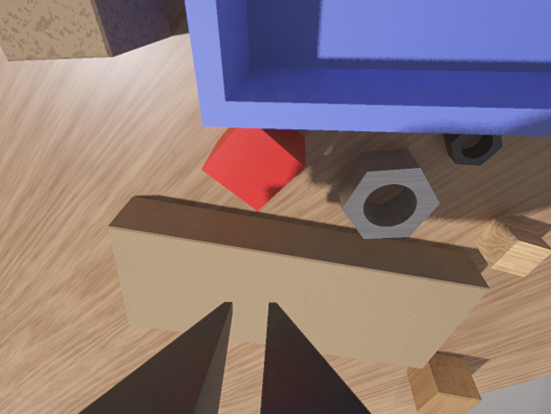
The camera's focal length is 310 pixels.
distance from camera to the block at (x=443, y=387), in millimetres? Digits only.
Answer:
219
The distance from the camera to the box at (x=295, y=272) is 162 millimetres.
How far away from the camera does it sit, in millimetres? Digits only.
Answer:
162
